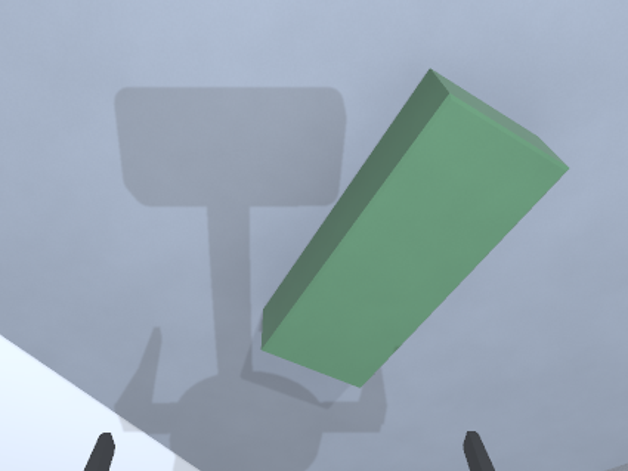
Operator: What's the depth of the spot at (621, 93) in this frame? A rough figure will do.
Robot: about 8 in
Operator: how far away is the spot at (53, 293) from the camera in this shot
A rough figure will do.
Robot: about 9 in
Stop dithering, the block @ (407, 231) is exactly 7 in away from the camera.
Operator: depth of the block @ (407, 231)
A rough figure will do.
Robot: 7 in
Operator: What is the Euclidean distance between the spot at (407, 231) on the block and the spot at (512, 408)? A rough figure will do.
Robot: about 6 in
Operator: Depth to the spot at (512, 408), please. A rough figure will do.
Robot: about 11 in
